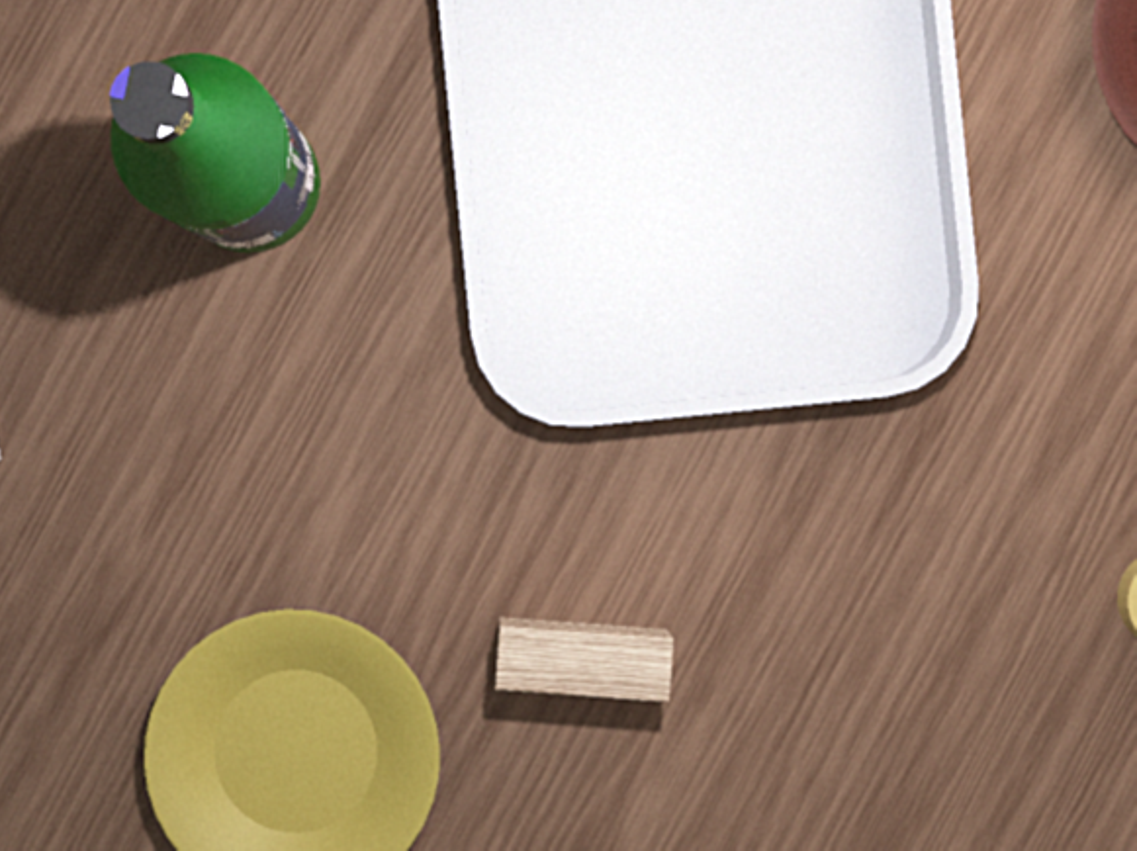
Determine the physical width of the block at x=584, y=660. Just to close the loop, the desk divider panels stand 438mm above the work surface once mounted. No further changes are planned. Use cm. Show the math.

Distance: about 102.7 cm
Edge pixels: (582, 695), (587, 625)
Span in the image = sqrt((587 - 582)^2 + (695 - 625)^2) = 70 px
Focal length: about 1990 px
Actual span = distance * span in the image / focal length = 102.7 * 70 / 1990 = 3.6 cm
